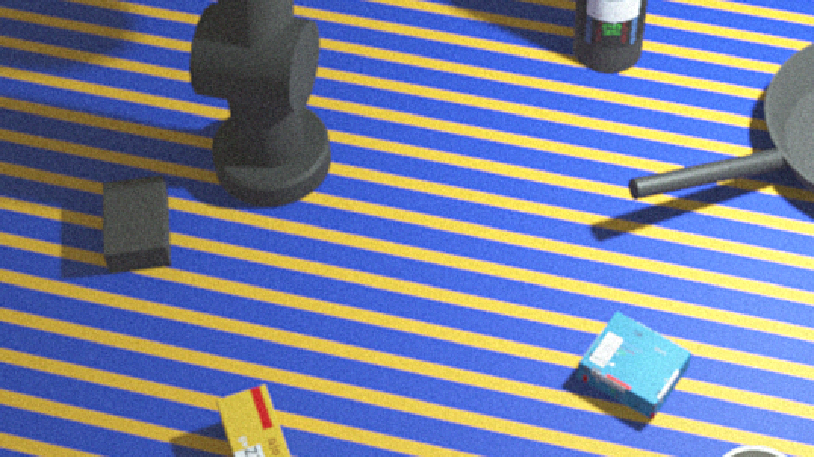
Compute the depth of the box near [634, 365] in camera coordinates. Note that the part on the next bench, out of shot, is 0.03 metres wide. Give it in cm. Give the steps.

Real span ≈ 8.4 cm
Endpoints: (595, 342), (674, 387)
Apparent span = sqrt((674 - 595)^2 + (387 - 342)^2) = 91 px
Focal length ≈ 1550 px
Depth = focal length * real span / apparent span = 1550 * 8.4 / 91 = 143.1 cm
